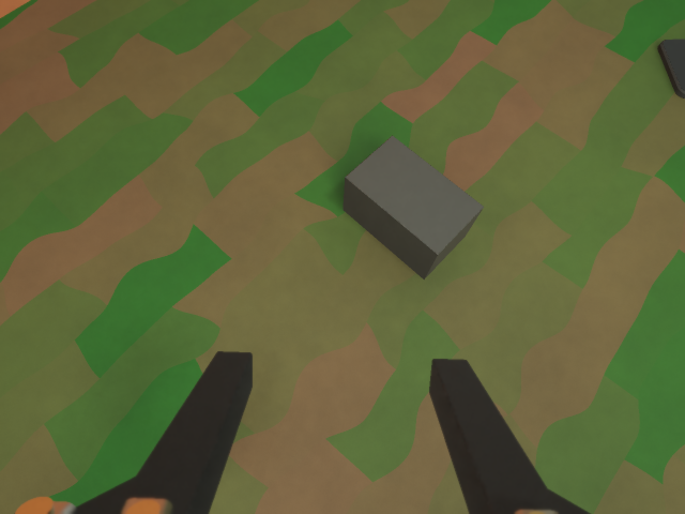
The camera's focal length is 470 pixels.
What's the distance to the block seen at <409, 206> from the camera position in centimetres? 36.3cm
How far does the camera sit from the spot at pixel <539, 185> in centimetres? 44cm
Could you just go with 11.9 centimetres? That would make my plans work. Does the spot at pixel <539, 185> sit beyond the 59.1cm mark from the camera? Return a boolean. False
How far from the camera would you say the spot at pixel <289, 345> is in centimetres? 37.5cm
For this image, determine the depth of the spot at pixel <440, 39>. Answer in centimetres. 50.9cm
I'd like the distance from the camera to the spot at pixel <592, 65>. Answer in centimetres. 50cm
